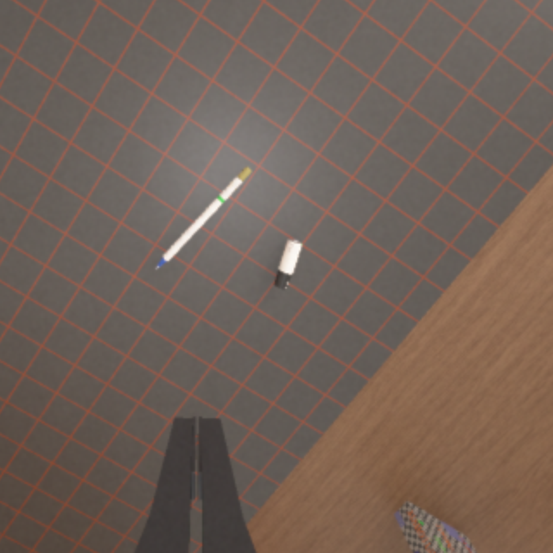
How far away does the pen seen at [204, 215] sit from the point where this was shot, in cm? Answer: 38.4
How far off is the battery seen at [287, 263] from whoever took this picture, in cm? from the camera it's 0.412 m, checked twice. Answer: 41.2
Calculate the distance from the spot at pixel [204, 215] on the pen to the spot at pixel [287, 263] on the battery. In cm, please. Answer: 9.6
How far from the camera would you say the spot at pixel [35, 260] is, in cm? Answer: 37.6
